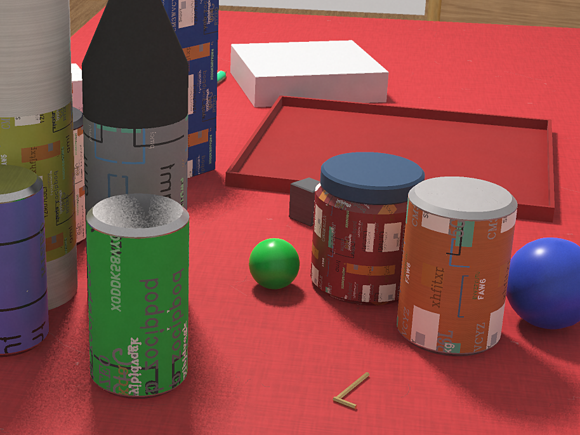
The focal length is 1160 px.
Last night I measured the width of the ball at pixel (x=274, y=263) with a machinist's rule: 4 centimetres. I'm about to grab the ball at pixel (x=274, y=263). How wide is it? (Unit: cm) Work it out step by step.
True size = 4.0 cm, as given
Answer: 4.0 cm
